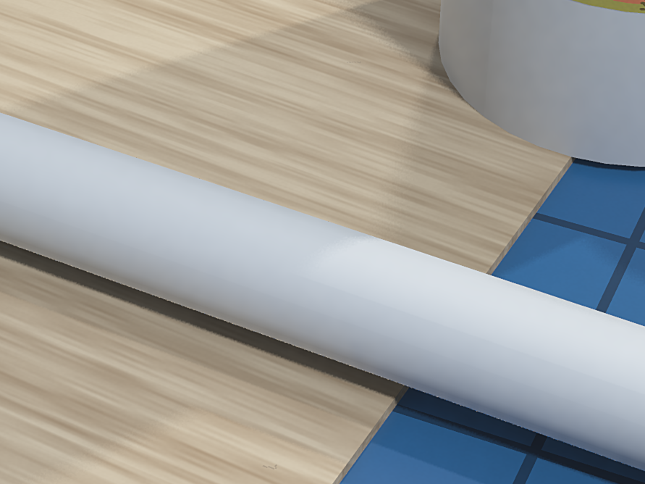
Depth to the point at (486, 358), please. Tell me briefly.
34.4 centimeters.
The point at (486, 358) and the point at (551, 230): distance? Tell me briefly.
Approximately 6.8 centimeters.
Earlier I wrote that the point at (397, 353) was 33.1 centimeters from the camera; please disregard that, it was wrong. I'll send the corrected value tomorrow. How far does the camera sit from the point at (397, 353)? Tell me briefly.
35.1 centimeters or so.
